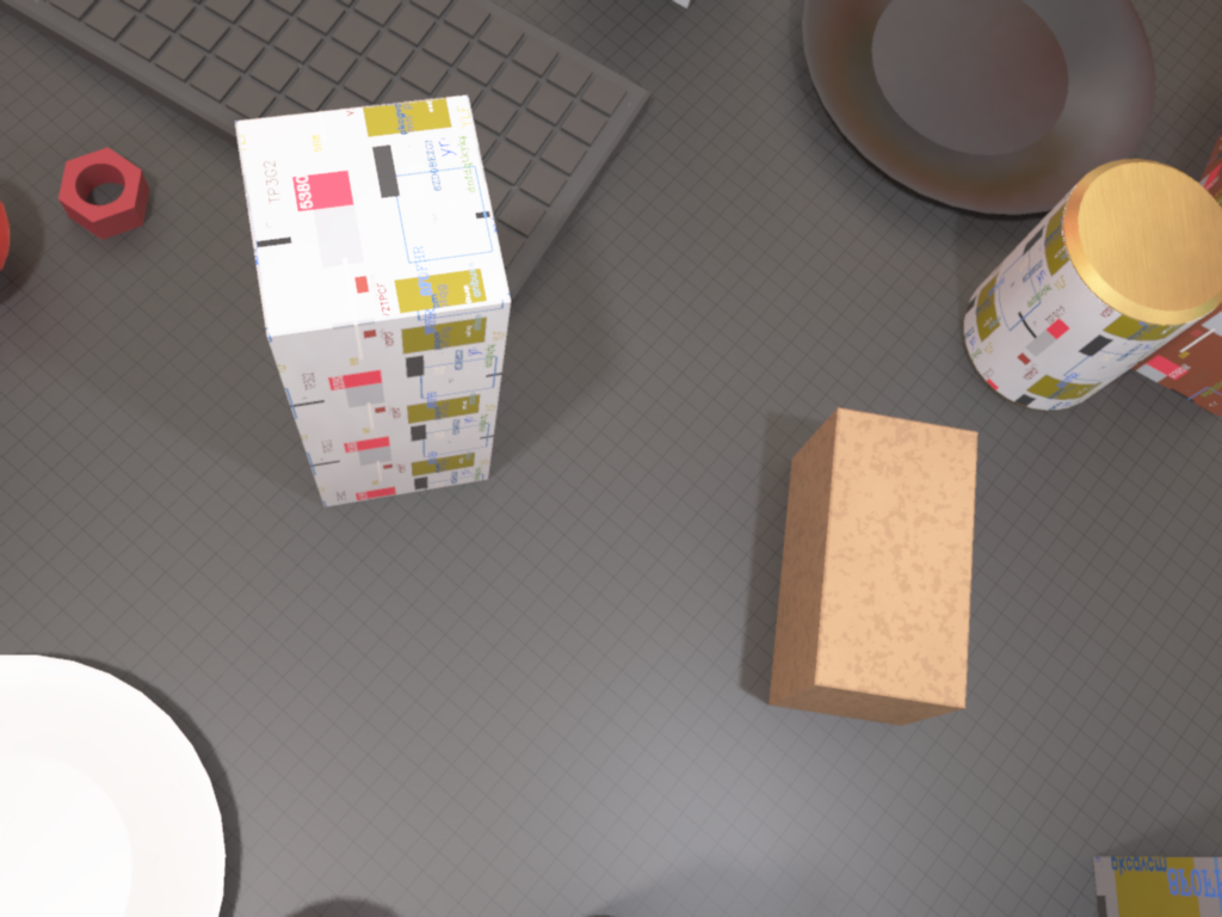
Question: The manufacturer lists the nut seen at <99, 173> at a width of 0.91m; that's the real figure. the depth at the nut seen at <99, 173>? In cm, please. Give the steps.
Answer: 0.91m can't be right, so I'll go by the picture.
Physical size ≈ 3.6 cm
Endpoints: (65, 207), (145, 179)
Size in the image = sqrt((145 - 65)^2 + (207 - 179)^2) = 85 px
Focal length ≈ 1260 px
Distance = focal length * physical size / size in the image = 1260 * 3.6 / 85 = 53.4 cm
